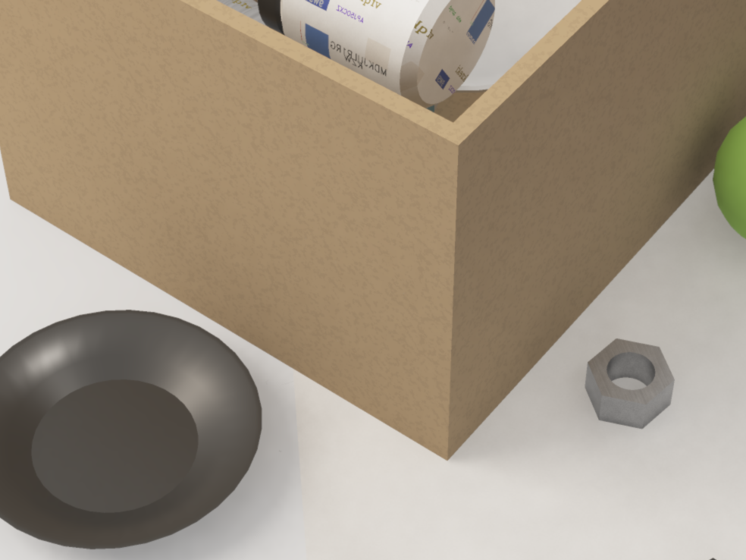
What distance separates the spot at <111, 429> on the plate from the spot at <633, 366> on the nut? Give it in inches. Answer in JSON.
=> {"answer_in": 10.5}
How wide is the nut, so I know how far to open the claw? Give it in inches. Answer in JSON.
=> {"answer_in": 1.7}
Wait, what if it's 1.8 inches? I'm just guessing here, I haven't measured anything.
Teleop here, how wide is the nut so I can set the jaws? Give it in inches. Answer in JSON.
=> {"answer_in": 1.7}
